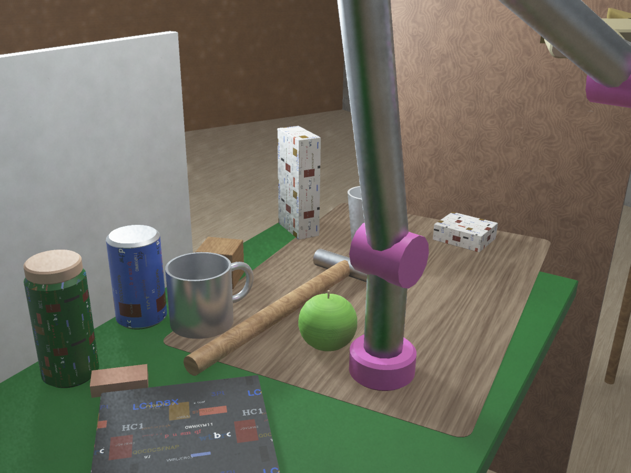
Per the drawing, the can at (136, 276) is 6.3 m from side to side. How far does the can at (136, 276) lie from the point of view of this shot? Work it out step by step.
6.3 m can't be right, so I'll go by the picture.
True size ≈ 6.3 cm
Endpoints: (111, 280), (163, 273)
Size in pixels = √((163 - 111)² + (280 - 273)²) = 52 px
Focal length ≈ 660 px
Distance from the camera = focal length · true size / size in pixels = 660 · 6.3 / 52 = 80.0 cm
